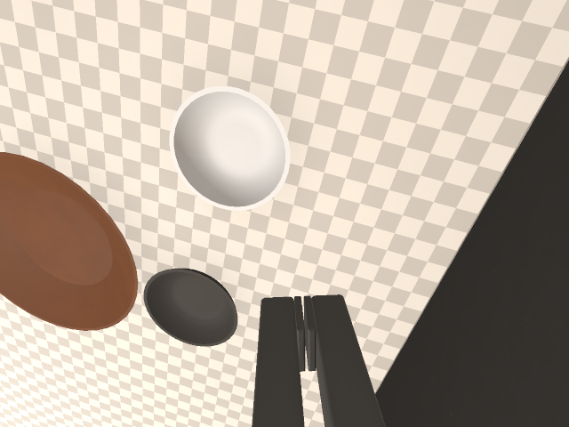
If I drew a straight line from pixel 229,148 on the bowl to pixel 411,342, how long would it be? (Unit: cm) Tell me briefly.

Straight line: 107.7 cm.

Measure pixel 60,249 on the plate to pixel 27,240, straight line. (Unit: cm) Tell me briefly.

Straight line: 3.5 cm.

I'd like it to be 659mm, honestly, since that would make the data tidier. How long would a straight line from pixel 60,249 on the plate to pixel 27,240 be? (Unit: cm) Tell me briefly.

~3.5 cm

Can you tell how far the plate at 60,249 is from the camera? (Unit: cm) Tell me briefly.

The depth is 29.2 cm.

